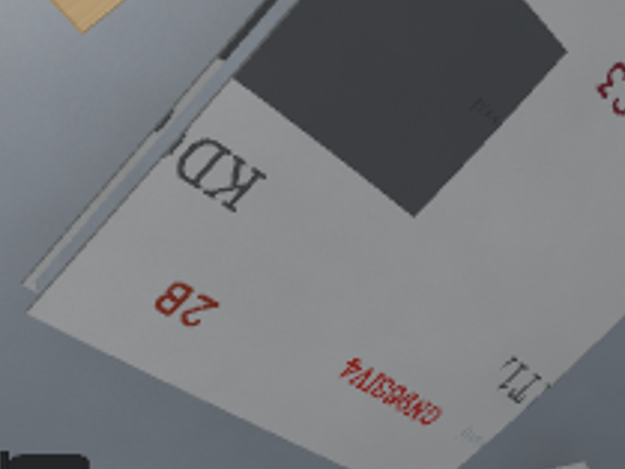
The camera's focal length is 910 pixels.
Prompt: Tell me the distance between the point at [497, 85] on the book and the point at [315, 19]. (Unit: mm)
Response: 39 millimeters

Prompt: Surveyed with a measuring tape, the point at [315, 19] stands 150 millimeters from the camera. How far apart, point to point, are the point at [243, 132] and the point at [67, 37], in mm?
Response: 34 millimeters

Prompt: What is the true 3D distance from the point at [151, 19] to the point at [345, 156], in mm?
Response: 44 millimeters

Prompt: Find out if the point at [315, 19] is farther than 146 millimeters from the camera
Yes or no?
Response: Yes

